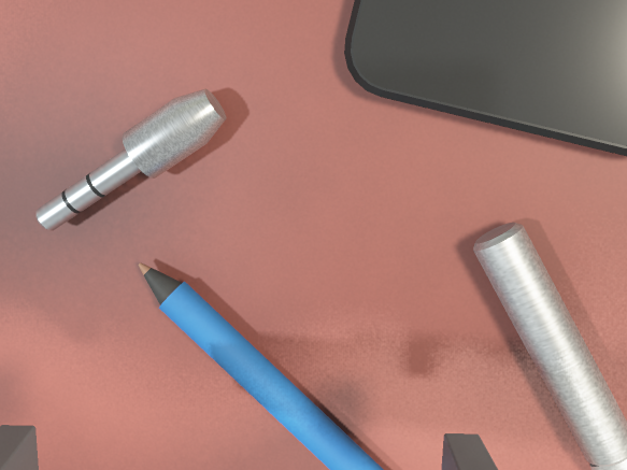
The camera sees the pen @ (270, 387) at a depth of 16.8 centimetres.
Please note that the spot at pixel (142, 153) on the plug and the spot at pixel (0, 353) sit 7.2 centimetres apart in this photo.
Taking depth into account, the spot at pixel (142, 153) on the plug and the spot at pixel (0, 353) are 7.2 centimetres apart.
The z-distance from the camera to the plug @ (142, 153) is 15.9 centimetres.
